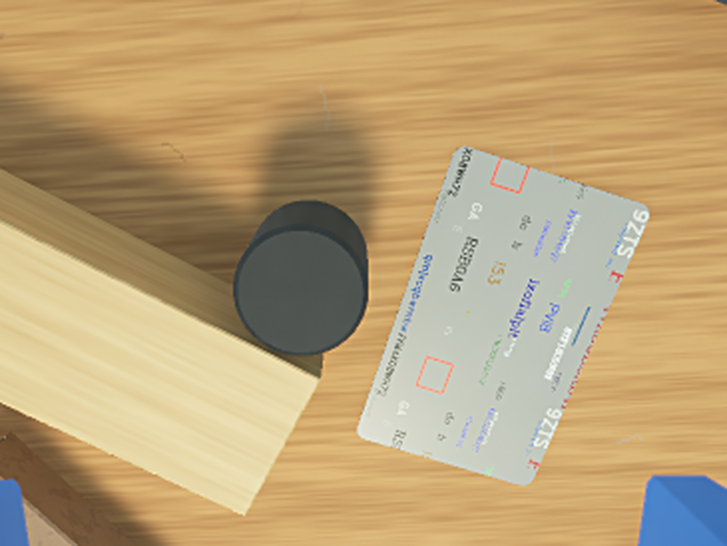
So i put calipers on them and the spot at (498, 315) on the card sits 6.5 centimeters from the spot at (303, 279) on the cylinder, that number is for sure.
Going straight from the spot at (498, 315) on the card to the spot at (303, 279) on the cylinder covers 6.5 centimeters.
